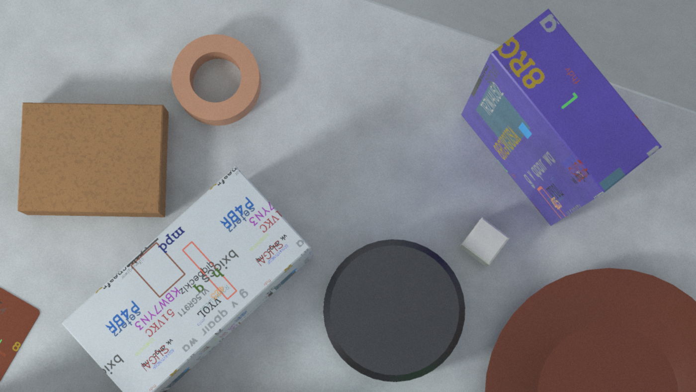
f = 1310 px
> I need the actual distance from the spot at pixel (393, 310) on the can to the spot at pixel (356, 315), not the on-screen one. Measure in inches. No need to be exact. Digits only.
1
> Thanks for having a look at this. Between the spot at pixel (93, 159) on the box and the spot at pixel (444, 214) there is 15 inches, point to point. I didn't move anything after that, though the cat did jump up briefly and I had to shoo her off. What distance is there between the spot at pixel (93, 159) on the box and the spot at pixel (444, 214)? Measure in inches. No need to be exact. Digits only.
15
